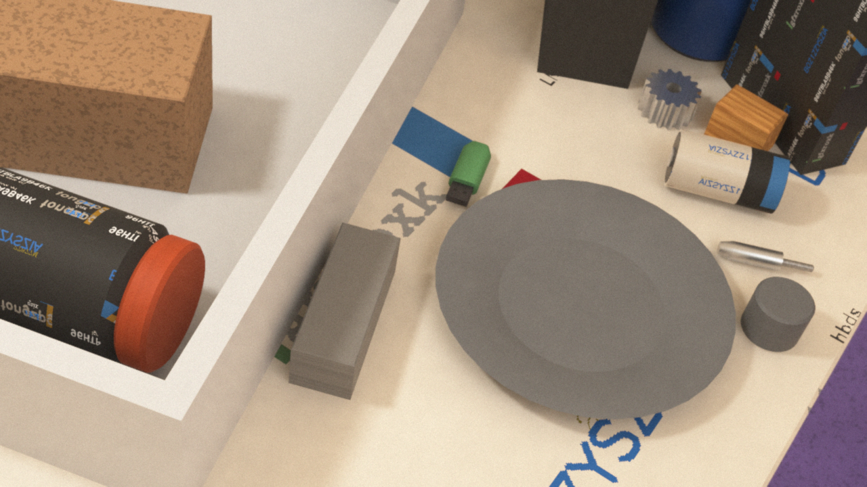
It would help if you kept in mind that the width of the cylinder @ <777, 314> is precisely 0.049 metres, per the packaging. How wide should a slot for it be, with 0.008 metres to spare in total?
0.057 metres

